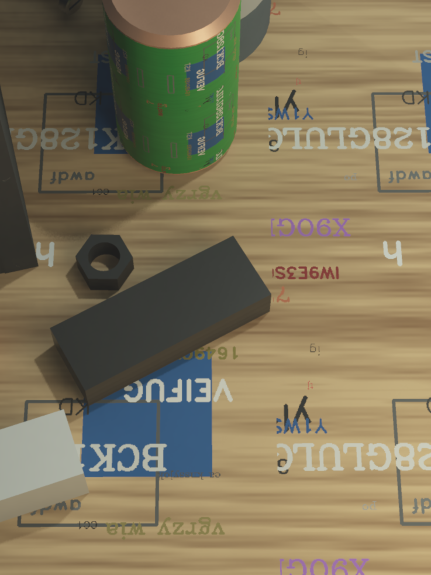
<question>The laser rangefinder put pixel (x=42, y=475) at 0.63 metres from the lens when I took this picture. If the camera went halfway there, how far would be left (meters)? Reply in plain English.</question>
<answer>That would be 0.315 metres.</answer>
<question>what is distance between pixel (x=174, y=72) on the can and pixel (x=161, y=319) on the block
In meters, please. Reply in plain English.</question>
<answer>0.127 metres</answer>
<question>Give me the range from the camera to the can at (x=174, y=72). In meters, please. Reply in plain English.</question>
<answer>The depth is 0.647 metres.</answer>
